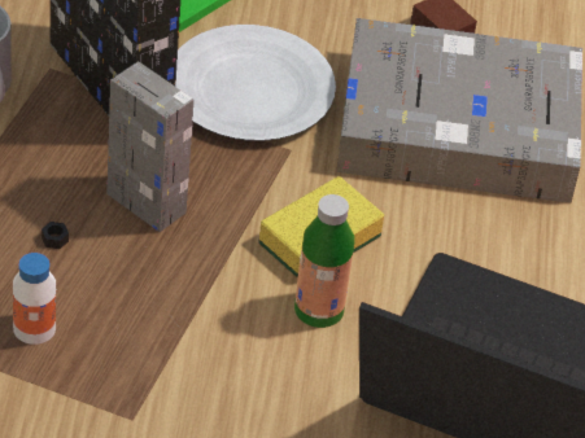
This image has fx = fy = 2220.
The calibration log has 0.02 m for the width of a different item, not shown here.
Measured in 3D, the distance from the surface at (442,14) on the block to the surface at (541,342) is 0.49 m.
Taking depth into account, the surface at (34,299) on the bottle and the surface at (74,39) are 0.4 m apart.
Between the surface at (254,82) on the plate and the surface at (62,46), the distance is 0.22 m.
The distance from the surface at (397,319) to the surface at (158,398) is 0.3 m.
